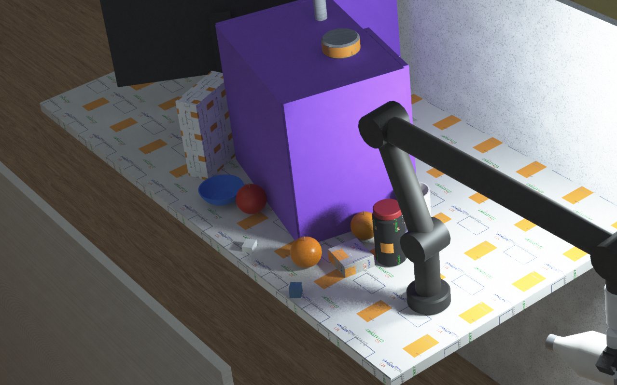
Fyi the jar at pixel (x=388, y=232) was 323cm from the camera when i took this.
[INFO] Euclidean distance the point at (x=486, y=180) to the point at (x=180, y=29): 136cm
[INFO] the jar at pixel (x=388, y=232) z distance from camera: 323cm
